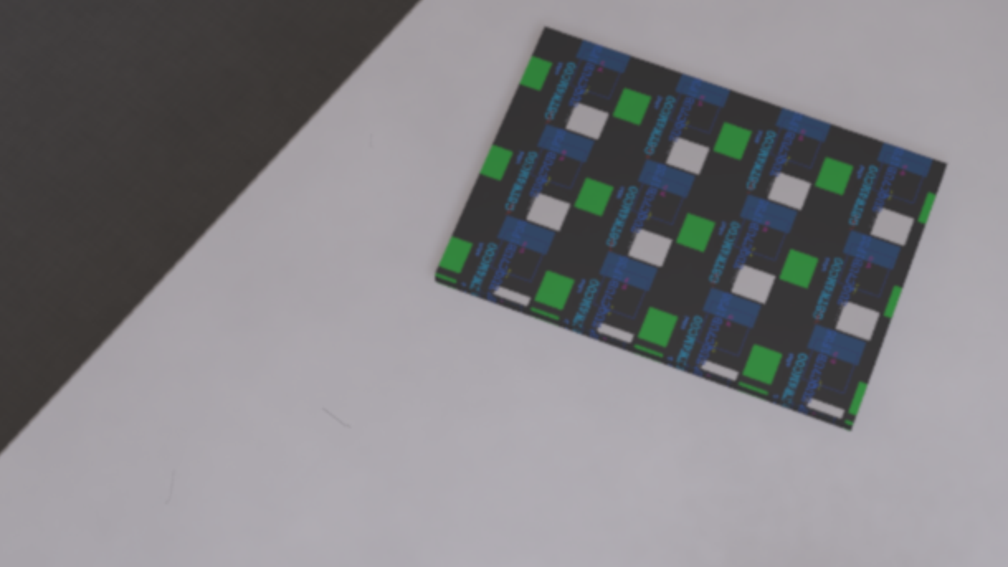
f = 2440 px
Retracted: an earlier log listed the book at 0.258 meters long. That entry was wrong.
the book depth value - 1.19 meters
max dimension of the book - 0.213 meters
